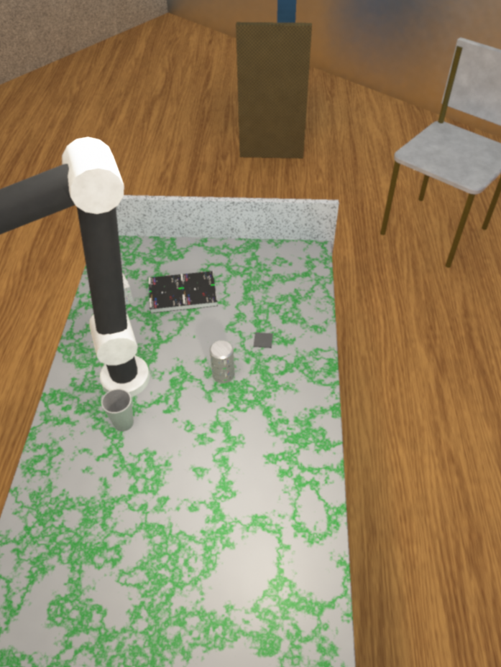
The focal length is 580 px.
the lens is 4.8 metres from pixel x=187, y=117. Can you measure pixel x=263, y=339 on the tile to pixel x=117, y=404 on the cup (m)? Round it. 0.6 metres
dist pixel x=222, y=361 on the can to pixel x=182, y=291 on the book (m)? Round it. 0.5 metres
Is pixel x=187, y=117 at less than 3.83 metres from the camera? No
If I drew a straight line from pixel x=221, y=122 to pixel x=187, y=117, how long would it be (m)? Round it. 0.28 metres
